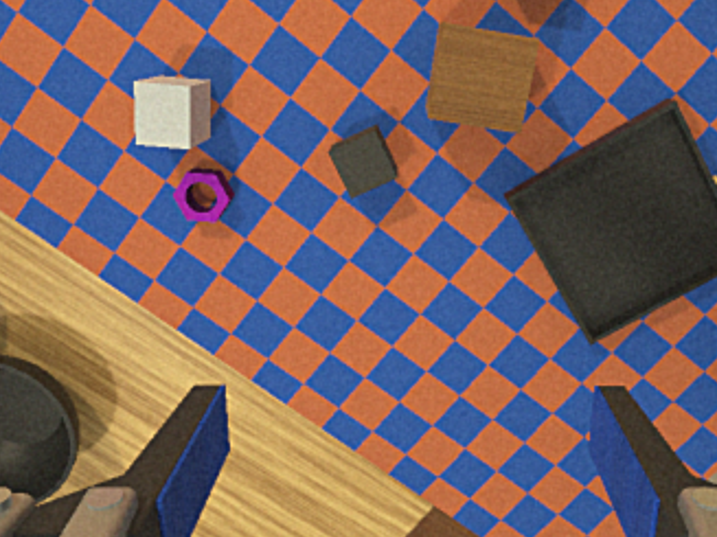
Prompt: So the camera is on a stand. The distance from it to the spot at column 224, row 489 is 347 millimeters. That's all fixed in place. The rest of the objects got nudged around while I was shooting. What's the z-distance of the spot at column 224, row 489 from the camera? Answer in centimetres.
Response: 34.7 centimetres.

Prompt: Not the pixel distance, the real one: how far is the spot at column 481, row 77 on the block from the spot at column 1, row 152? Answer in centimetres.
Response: 19.1 centimetres.

